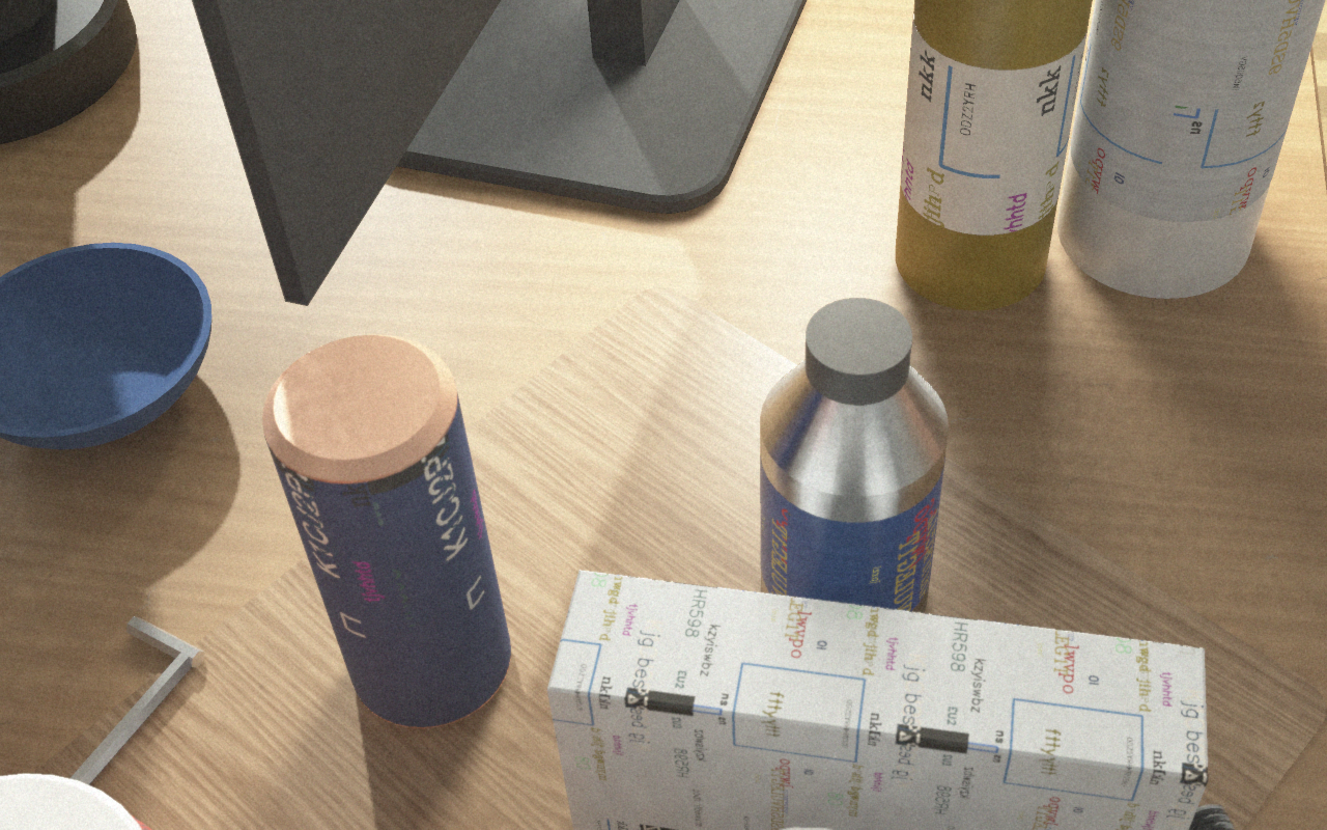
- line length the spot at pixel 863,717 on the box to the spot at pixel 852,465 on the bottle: 8 centimeters
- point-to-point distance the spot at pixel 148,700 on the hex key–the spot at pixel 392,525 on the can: 14.3 centimeters
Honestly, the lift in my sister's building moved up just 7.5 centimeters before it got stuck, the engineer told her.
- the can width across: 5.1 centimeters
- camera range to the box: 42.7 centimeters
